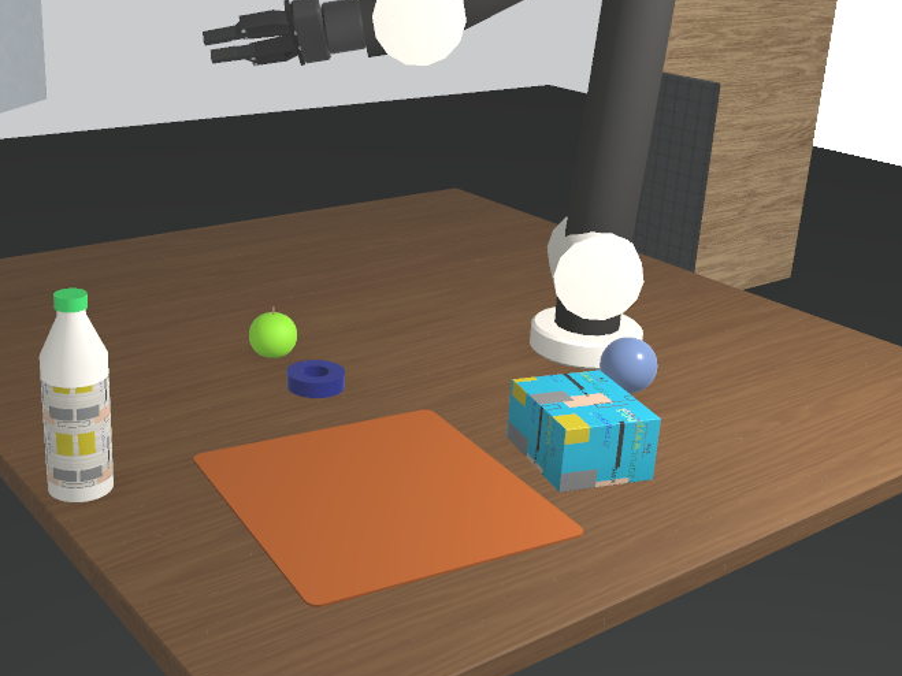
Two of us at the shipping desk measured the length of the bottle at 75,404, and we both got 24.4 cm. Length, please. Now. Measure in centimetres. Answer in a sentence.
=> No need to estimate: it's 24.4 cm.
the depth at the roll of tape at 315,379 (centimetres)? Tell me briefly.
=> 161.8 cm from the camera.
